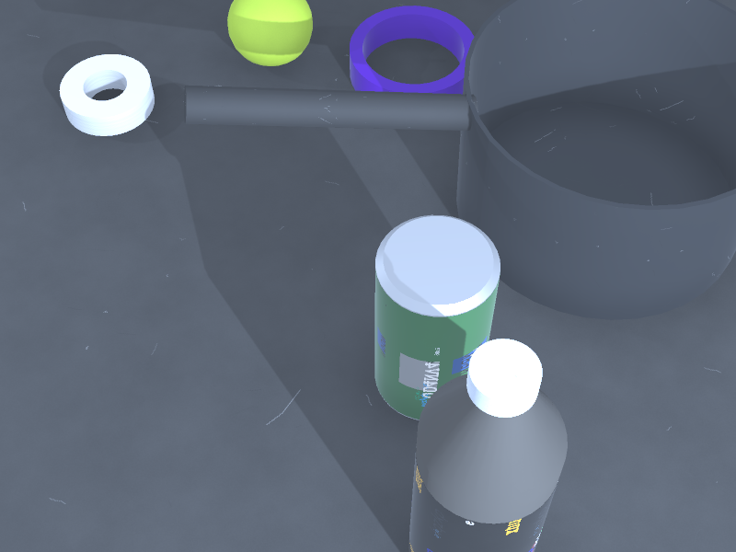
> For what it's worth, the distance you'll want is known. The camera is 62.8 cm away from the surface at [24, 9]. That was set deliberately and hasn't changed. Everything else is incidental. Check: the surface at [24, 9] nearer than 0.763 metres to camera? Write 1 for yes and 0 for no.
1
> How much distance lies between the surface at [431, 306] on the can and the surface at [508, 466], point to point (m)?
0.083 metres.
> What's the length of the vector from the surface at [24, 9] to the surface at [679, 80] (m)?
0.378 metres.
